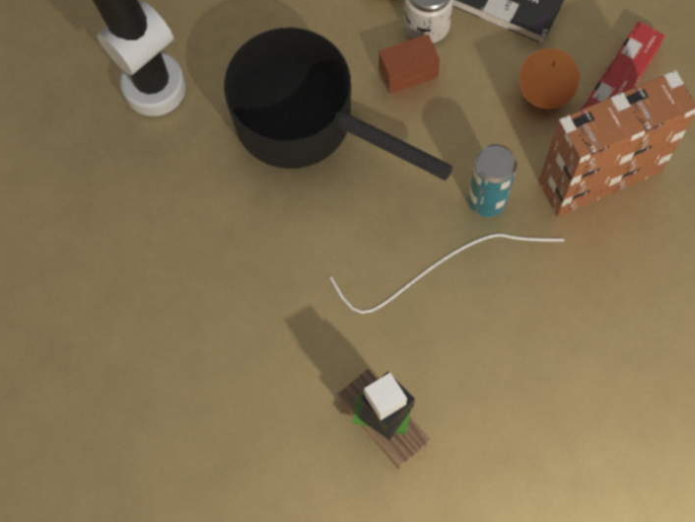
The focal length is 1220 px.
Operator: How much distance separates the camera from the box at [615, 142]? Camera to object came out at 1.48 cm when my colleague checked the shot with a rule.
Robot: About 1.48 m, going by the photo. Is 1.48 cm a typo?
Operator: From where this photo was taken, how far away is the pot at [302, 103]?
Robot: approx. 1.72 m
